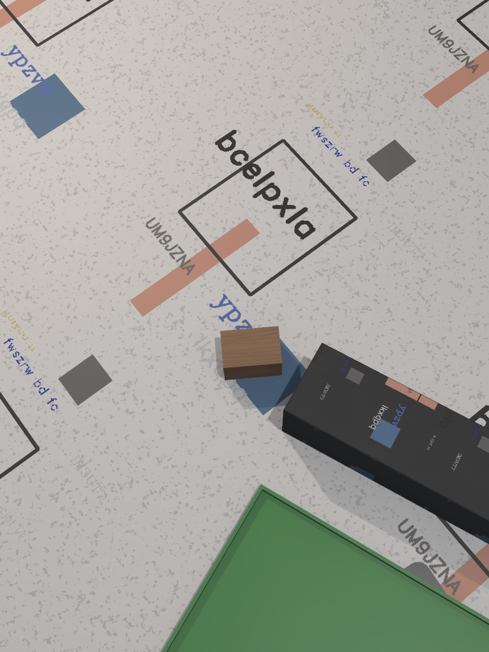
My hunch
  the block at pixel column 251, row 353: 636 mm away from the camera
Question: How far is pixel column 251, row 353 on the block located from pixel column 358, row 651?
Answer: 252 mm.

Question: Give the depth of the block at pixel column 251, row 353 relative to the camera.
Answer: 733 mm.

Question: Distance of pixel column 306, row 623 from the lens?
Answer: 684 mm.

